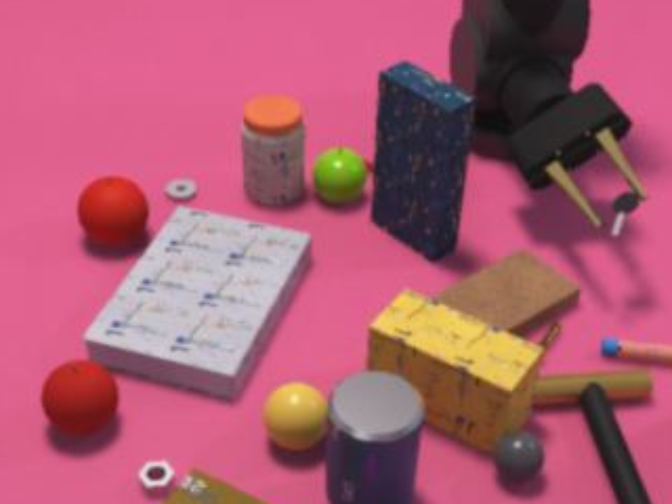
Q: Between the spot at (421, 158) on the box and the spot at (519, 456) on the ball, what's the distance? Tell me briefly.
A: ~33.4 centimetres
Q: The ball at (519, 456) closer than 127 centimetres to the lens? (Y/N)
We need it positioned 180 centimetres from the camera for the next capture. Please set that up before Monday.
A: Y
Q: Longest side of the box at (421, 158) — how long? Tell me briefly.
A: It's about 18.7 centimetres long.
